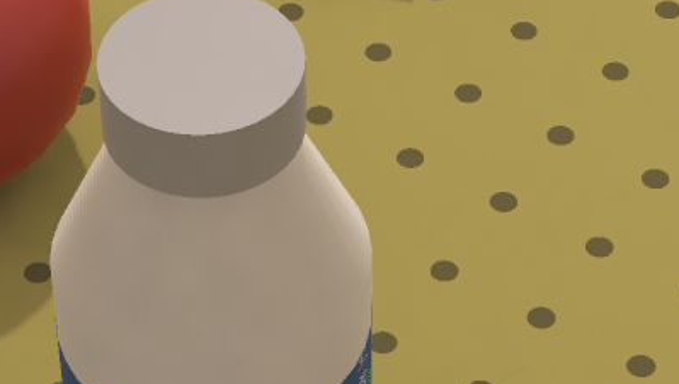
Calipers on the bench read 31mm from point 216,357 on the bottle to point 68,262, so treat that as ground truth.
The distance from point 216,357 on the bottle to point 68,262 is 31mm.
